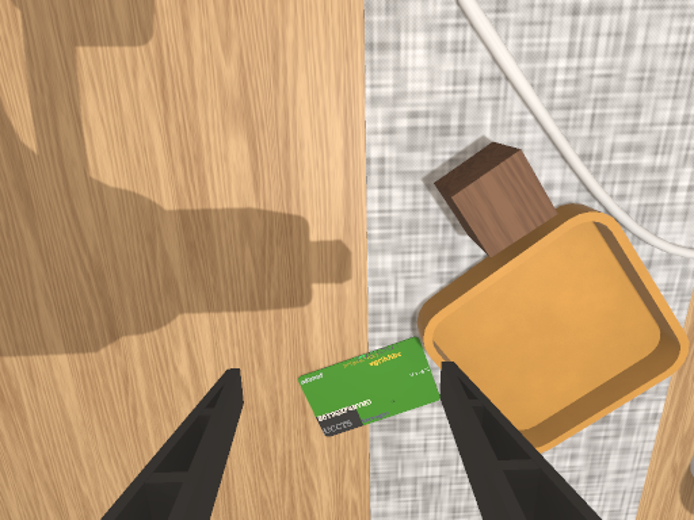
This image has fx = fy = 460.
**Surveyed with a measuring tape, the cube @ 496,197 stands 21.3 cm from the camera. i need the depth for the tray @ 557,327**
27.8 cm

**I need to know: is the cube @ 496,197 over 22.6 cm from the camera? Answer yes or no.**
No

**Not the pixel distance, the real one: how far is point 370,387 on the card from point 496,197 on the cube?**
14.5 cm

